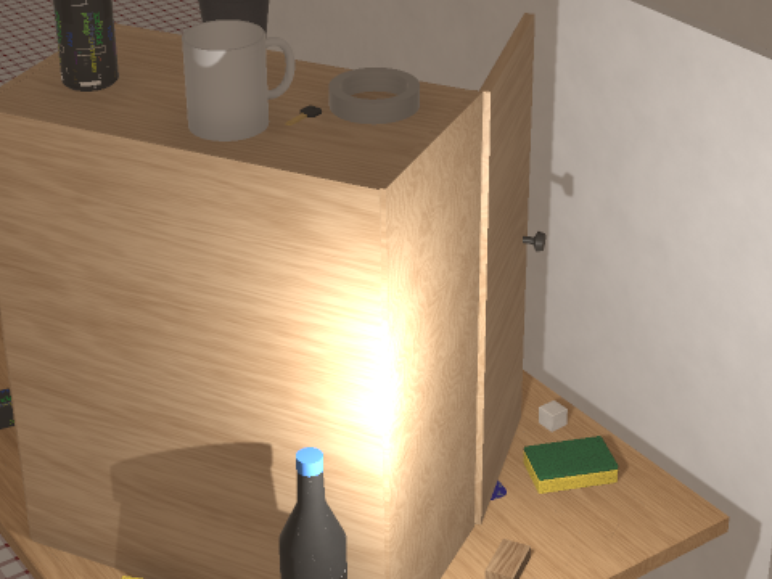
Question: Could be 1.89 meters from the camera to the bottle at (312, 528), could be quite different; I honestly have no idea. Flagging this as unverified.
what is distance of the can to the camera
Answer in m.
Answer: The can sits about 1.85 meters away.

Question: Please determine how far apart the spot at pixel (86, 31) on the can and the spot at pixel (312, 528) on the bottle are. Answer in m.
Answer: It comes to 0.61 meters.

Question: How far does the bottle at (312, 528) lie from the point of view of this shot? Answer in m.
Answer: I'd estimate 1.81 meters.

